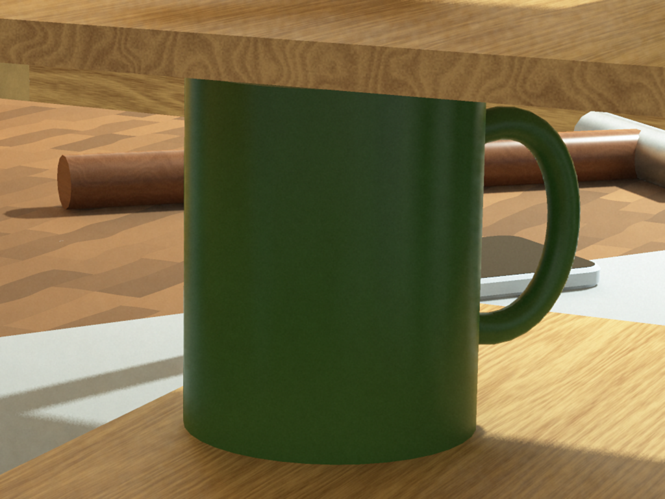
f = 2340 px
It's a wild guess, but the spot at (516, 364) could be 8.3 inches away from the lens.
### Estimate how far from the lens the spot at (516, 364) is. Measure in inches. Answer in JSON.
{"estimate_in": 30}

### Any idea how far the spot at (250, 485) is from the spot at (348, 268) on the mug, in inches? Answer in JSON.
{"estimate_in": 2.5}

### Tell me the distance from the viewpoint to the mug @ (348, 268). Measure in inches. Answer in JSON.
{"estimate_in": 25.1}

